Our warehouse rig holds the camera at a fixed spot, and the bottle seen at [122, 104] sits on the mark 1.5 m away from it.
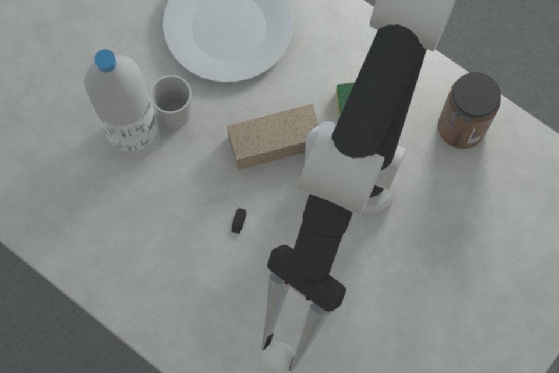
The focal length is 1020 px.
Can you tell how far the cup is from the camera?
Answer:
Depth: 1.73 m.
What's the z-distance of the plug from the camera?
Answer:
That's 1.68 m.
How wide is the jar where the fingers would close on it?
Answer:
0.08 m
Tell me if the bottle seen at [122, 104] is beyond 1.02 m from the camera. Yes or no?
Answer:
yes
